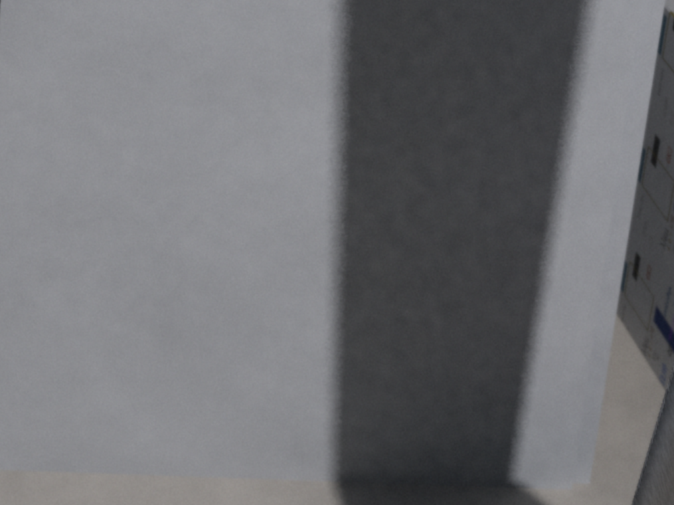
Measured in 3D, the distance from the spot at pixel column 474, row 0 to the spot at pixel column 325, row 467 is 251 mm.
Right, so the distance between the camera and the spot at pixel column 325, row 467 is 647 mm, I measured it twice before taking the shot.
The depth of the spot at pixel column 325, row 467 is 647 mm.
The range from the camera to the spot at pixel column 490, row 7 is 472 mm.
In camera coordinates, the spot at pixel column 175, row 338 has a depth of 593 mm.
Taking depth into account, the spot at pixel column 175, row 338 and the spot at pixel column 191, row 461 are 80 mm apart.
